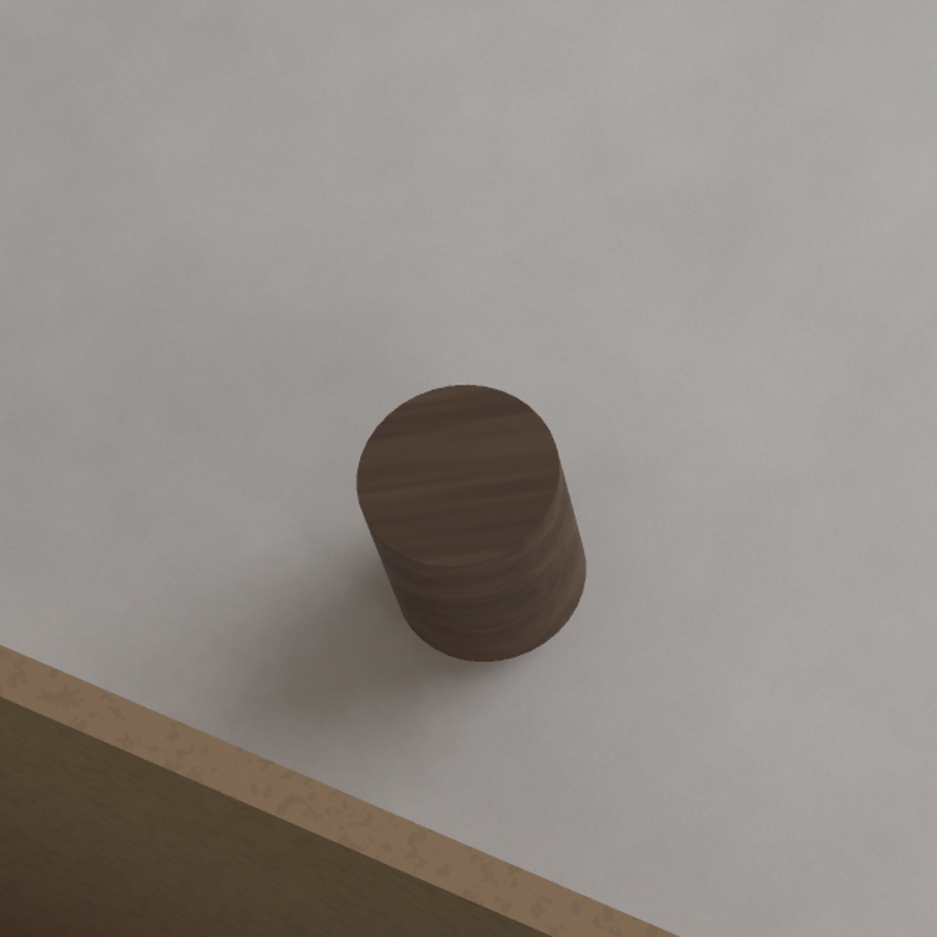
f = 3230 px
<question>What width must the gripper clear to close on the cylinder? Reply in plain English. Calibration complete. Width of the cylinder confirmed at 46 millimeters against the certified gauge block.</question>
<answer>46 millimeters wide.</answer>
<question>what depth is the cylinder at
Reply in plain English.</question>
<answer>737 millimeters.</answer>
